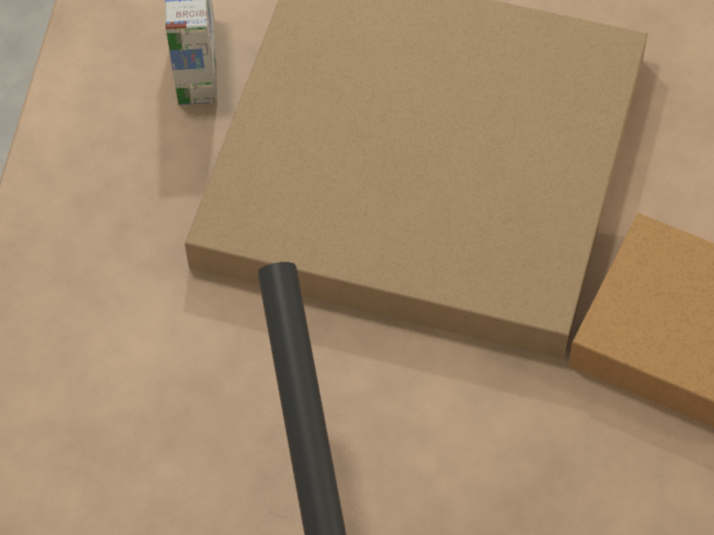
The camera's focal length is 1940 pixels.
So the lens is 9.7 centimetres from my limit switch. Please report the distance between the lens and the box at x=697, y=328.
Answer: The camera is 117 centimetres from the box at x=697, y=328.
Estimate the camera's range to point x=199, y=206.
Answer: Depth: 121.9 centimetres.
